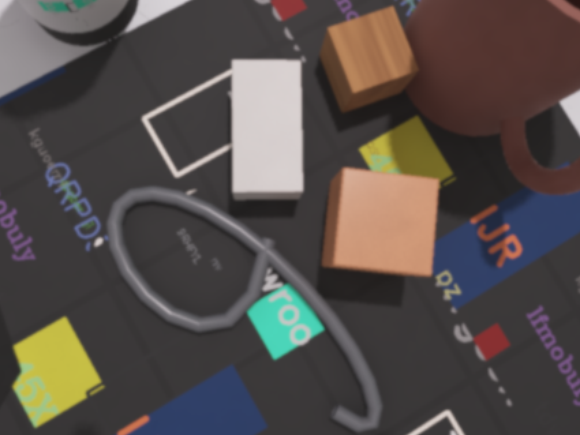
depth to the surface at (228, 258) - 255 millimeters
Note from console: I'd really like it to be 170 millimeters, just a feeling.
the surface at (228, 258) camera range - 255 millimeters
